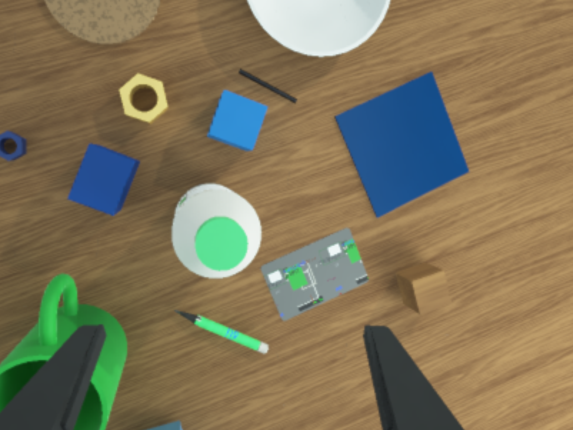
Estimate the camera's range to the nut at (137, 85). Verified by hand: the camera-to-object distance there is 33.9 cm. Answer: 33.9 cm
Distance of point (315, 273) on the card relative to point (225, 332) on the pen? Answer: around 9.2 cm
